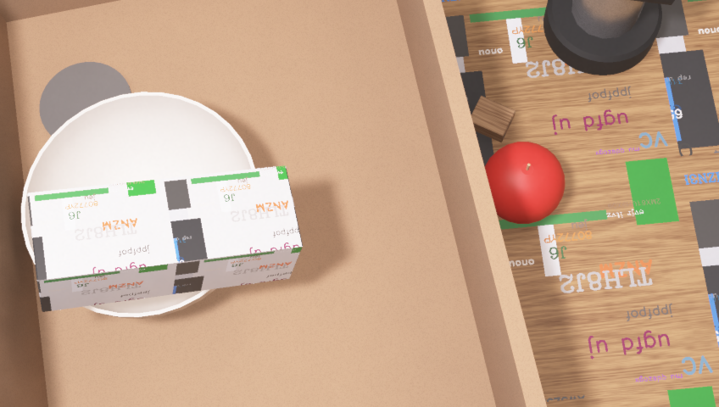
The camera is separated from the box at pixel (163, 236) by 809 millimeters.
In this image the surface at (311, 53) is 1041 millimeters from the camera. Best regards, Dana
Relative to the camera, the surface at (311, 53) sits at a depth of 1041 millimeters.
